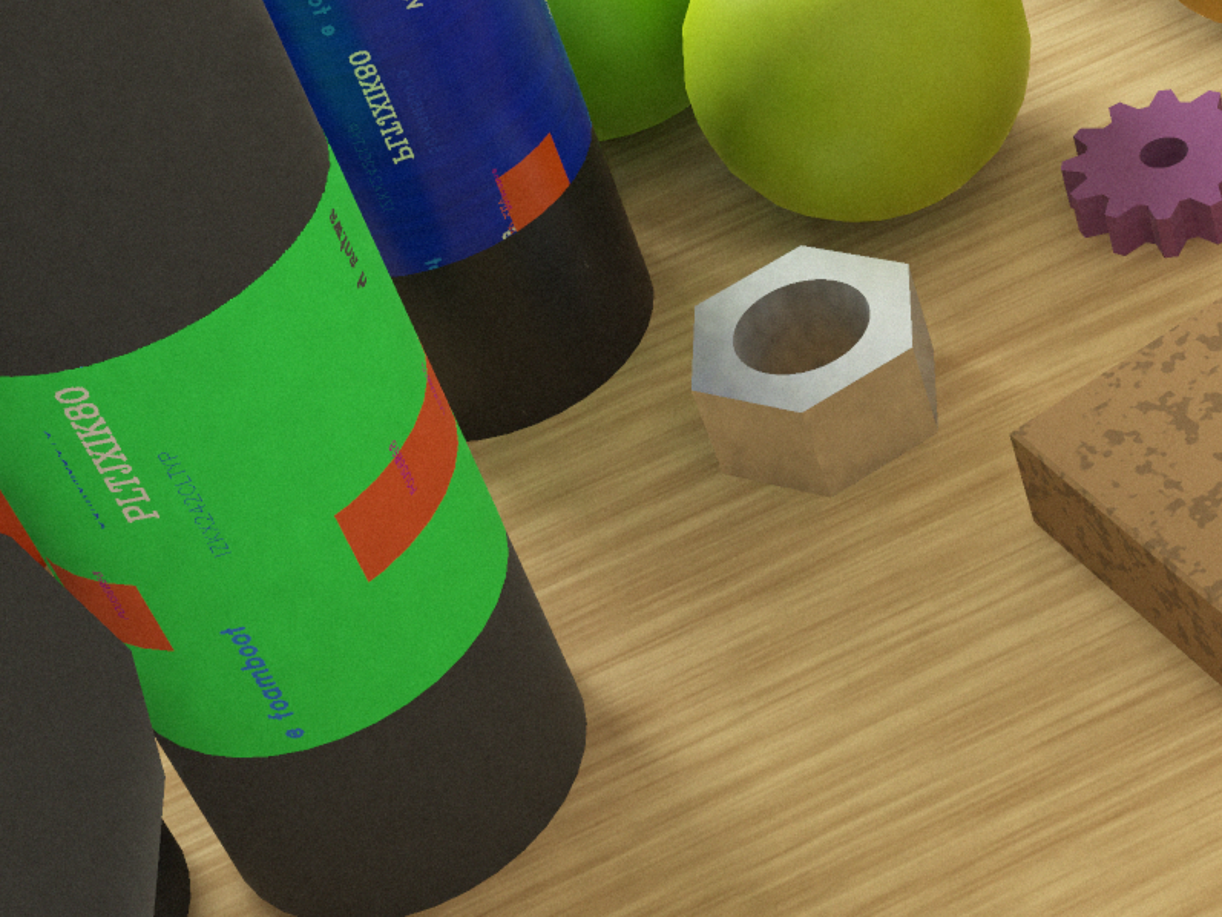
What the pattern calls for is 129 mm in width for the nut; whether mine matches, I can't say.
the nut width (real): 41 mm
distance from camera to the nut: 453 mm
